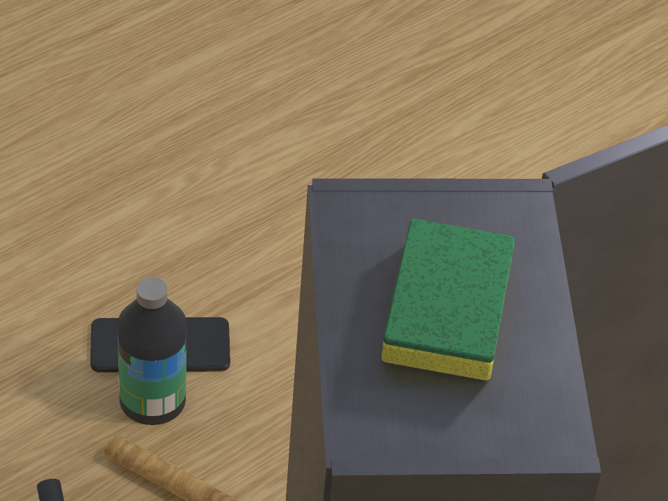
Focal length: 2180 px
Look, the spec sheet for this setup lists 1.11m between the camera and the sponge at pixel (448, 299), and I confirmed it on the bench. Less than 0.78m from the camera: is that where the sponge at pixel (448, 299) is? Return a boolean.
False
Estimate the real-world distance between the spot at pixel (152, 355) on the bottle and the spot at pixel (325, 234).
0.53m.
